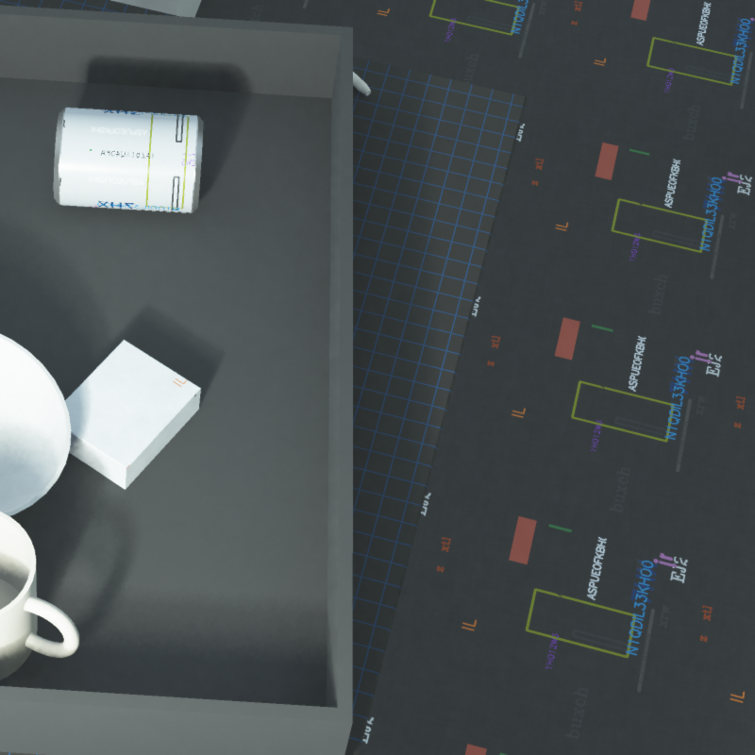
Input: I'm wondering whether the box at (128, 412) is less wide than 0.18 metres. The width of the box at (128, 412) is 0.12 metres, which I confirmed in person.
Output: yep
